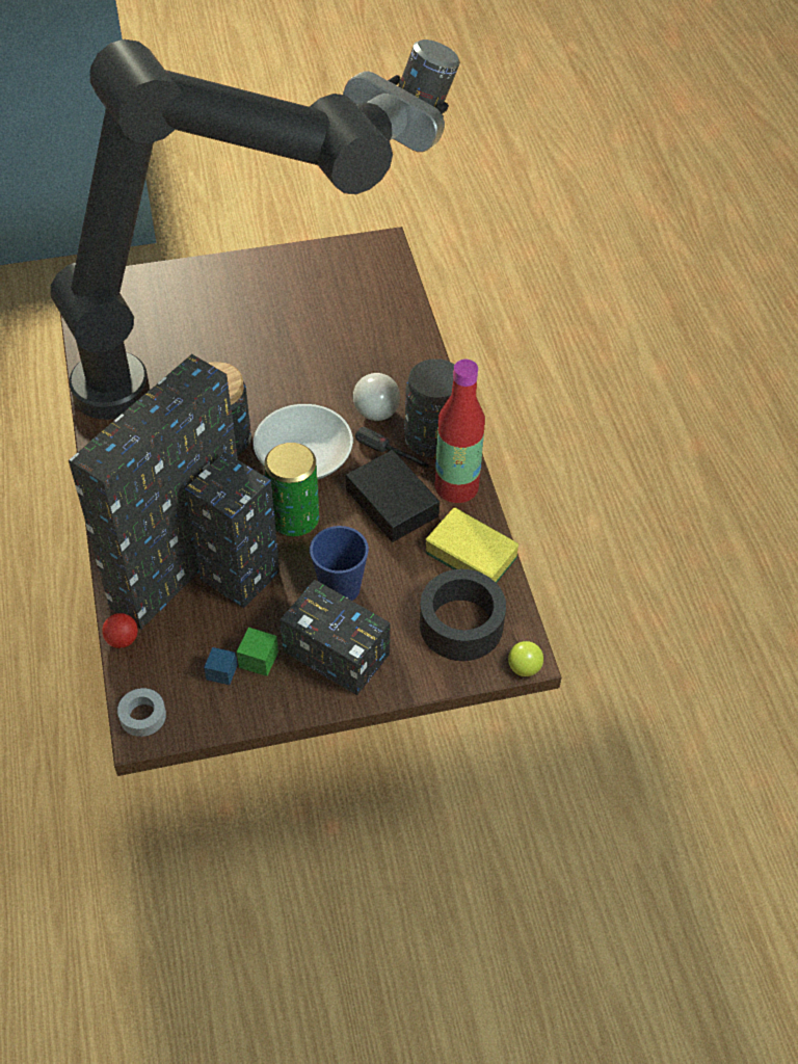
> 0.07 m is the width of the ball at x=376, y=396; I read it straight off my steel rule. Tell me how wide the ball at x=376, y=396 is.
0.07 m.
